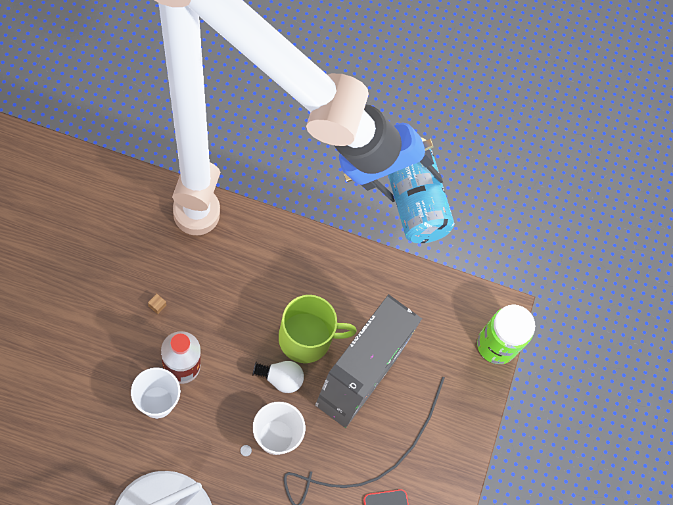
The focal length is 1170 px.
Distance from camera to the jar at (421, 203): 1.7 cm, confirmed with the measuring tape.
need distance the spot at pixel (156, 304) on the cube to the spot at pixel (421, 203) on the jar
approx 0.53 m
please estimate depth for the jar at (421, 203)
Roughly 1.66 m. The 1.7 cm figure must have the wrong number or unit.
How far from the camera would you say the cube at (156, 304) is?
Its depth is about 1.95 m.
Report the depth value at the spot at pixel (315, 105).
1.4 m.
